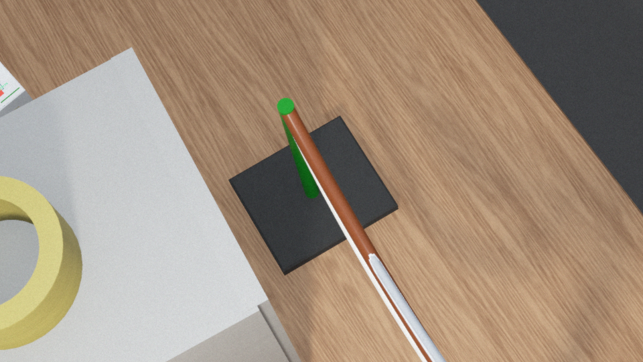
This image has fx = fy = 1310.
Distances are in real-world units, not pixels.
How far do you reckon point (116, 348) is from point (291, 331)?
30.2 cm
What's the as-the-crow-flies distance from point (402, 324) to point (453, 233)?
16 cm
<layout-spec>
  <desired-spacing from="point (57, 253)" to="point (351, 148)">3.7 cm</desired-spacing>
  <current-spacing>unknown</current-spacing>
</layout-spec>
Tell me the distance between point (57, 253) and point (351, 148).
40.2 cm
